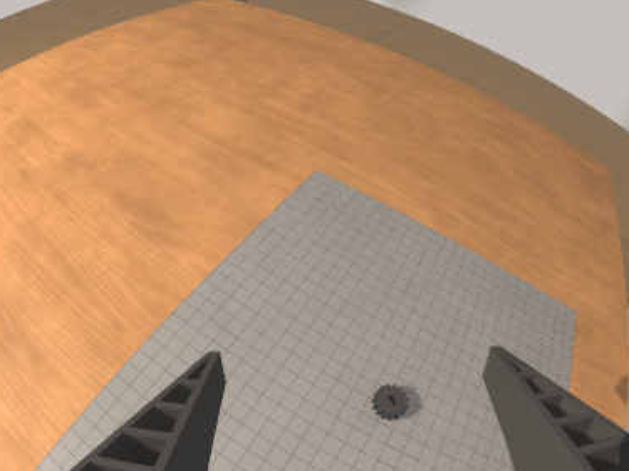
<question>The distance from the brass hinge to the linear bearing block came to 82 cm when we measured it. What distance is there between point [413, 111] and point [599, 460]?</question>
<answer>53.1 cm</answer>
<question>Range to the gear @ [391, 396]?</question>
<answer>23.6 cm</answer>
